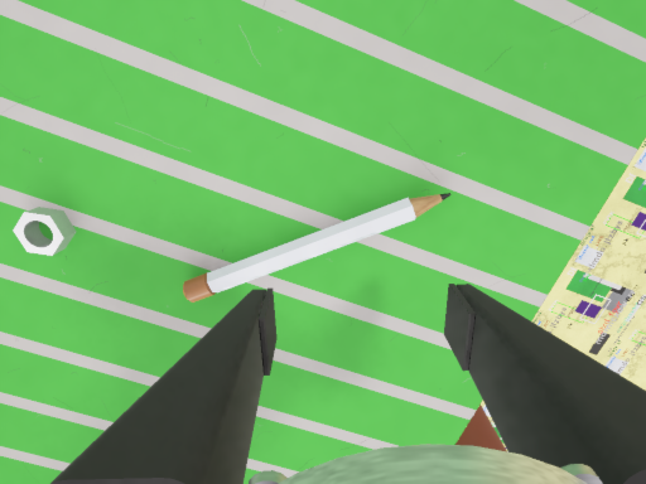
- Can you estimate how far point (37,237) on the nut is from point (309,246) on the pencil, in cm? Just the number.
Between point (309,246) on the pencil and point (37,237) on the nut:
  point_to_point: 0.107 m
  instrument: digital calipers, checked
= 10.7
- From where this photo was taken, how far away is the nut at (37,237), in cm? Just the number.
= 15.1
